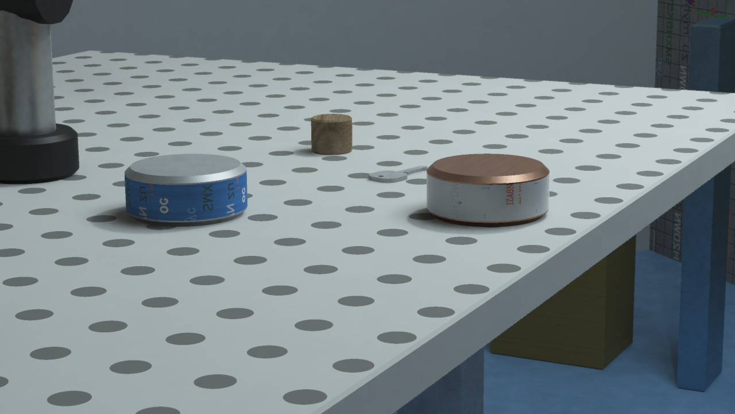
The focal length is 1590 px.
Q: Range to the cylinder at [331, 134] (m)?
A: 1.311 m
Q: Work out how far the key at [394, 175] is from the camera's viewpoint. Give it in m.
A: 1.223 m
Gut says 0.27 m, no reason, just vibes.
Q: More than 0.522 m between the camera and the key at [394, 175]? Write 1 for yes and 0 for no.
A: 1
